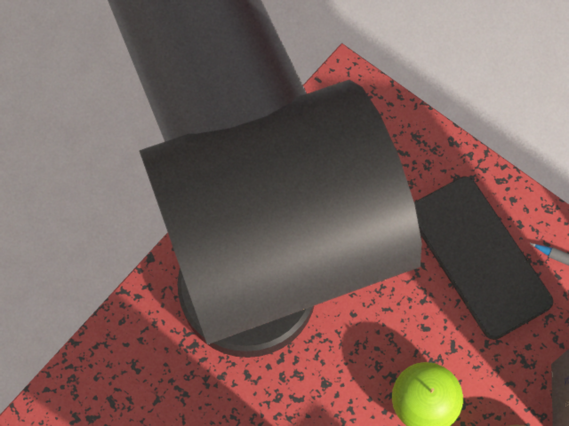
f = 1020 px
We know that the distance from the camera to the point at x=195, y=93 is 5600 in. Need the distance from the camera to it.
I think there's been a mix-up: it looks like 19.1 in, not 5600 in.
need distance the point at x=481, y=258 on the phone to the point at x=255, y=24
roughly 20.9 in
